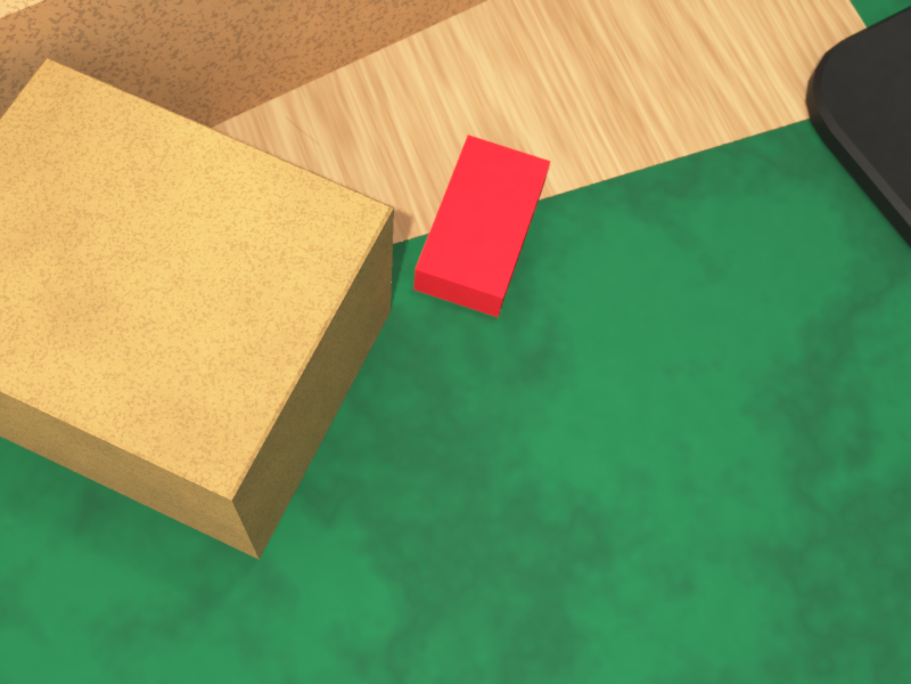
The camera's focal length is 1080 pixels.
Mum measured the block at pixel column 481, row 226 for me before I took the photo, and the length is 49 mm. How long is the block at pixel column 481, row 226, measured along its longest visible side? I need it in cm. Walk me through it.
Physical span: about 4.9 cm (given)
So the length is 4.9 cm.
